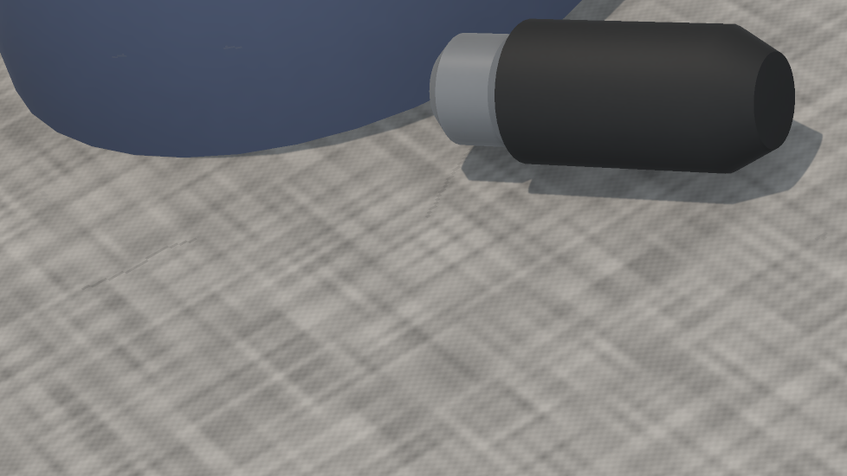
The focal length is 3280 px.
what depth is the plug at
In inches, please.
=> About 18.5 inches.
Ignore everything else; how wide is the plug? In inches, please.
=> About 0.8 inches.
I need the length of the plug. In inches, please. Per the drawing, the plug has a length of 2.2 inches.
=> 2.2 inches.
